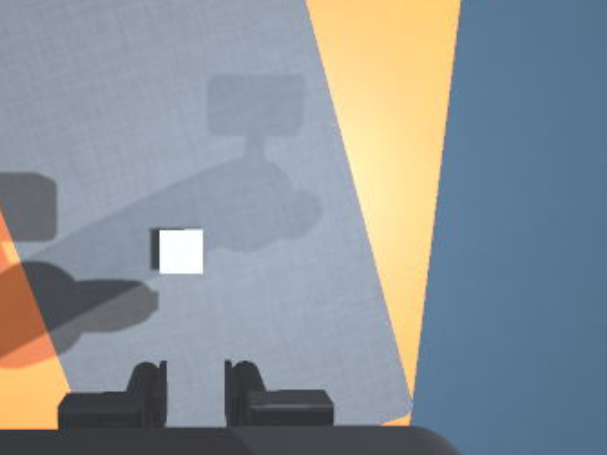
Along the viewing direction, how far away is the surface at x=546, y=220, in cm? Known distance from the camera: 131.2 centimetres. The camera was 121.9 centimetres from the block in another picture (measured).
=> 131.2 centimeters
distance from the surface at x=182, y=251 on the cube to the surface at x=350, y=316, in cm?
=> 17 centimeters
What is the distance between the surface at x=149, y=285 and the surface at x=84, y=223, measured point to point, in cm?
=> 7.7 centimeters
